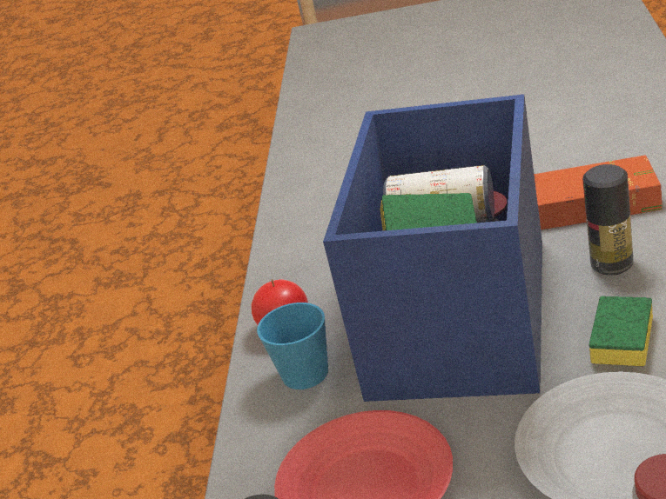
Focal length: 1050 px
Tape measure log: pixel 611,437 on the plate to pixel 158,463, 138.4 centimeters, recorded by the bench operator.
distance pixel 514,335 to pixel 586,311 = 18.1 centimeters
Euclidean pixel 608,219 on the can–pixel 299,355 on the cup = 40.5 centimeters
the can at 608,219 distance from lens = 125 centimeters
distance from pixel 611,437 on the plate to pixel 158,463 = 138.4 centimeters
